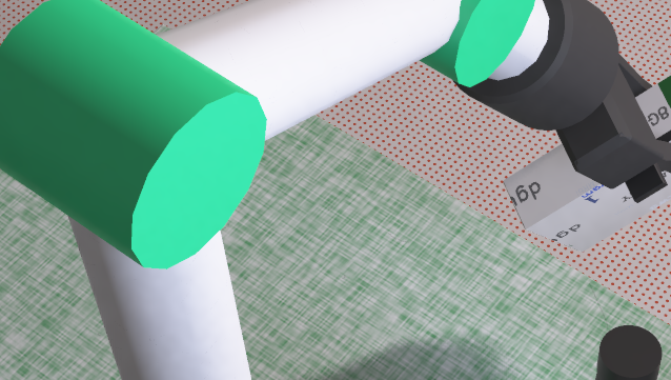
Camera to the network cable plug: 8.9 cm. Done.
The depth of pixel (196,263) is 64 cm.
